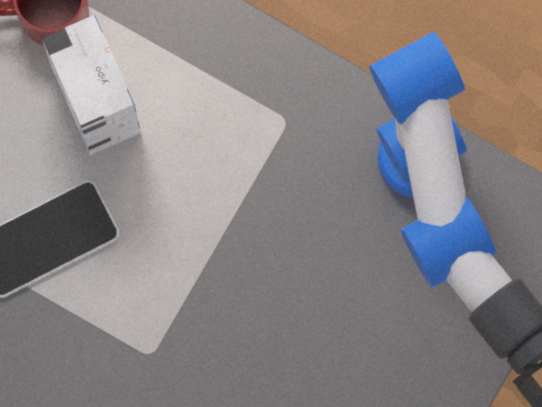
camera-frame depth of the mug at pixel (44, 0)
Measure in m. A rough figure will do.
4.3 metres.
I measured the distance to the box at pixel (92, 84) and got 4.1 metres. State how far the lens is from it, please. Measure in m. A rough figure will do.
4.1 metres.
